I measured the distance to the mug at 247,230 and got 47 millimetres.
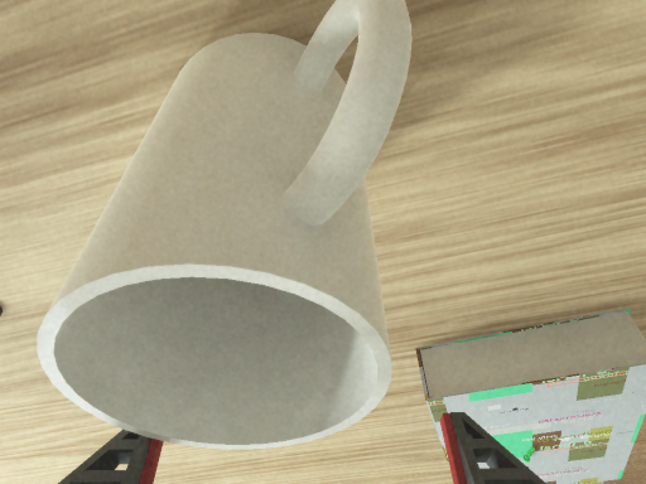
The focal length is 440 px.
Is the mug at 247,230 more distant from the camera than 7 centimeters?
No.
